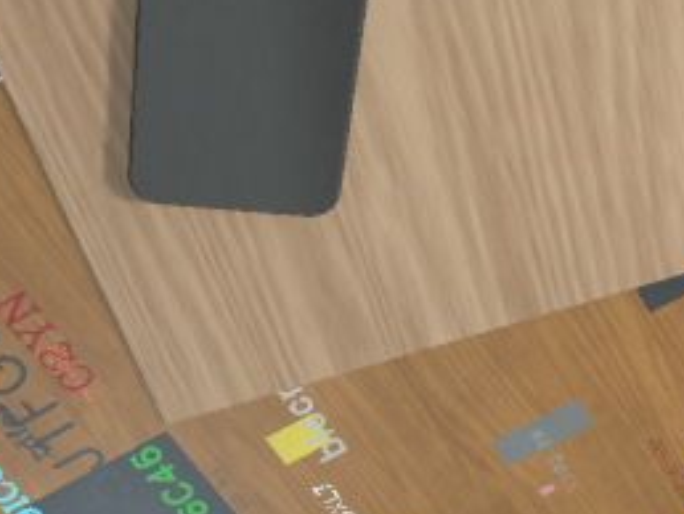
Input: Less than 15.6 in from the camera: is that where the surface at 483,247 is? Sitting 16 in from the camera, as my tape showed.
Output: no
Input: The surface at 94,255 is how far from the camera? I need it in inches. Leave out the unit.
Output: 15.6
